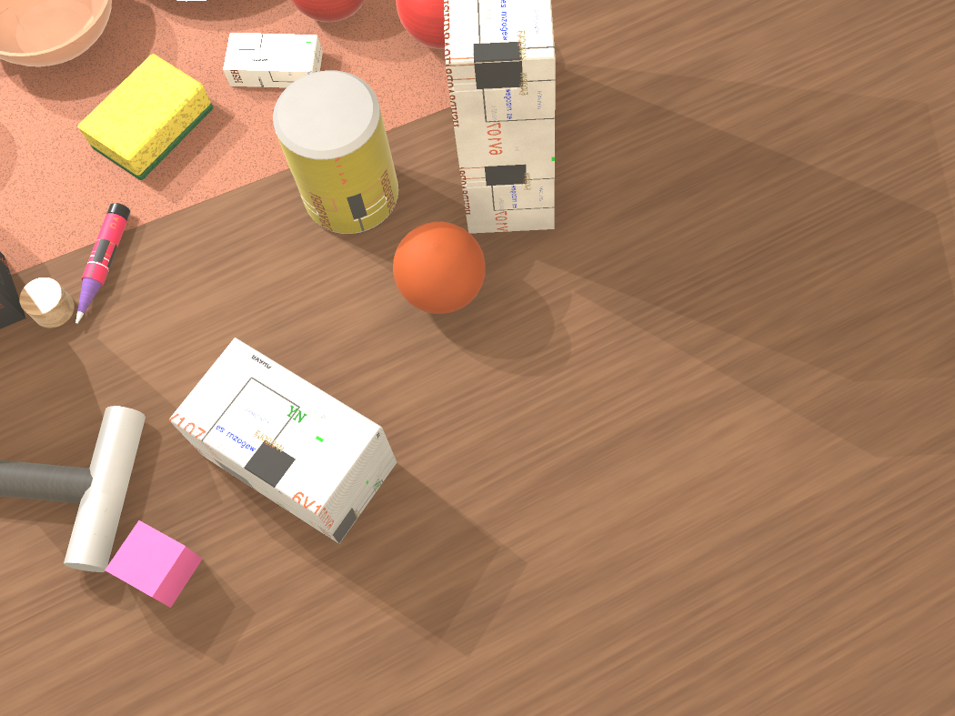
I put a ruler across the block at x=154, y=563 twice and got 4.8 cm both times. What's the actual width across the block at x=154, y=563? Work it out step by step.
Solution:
Actual size ≈ 4.8 cm (as stated)
There's nothing to calculate: the width is 4.8 cm.
